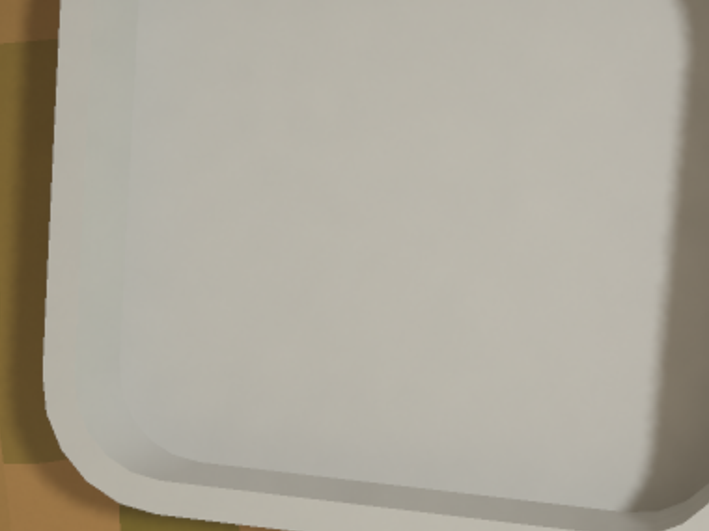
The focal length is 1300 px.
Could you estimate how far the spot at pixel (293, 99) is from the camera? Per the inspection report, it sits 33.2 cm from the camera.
33.2 cm

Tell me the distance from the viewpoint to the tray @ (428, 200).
32.3 cm

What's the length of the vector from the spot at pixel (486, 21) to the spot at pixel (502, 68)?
1.2 cm

